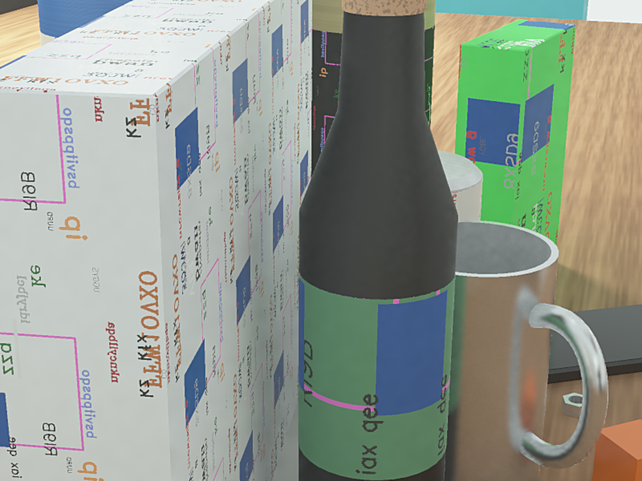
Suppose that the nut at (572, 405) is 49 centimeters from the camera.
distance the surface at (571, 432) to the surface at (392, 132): 19.3 centimeters.
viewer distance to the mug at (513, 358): 40.7 centimeters.
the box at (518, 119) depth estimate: 55.9 centimeters.
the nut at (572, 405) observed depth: 49 centimeters.
